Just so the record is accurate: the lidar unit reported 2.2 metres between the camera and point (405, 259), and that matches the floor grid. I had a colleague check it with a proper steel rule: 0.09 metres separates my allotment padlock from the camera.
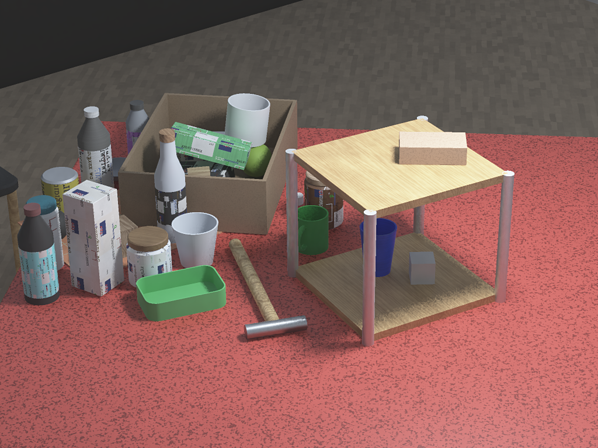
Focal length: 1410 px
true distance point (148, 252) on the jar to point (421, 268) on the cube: 0.41 metres
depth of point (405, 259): 2.2 metres
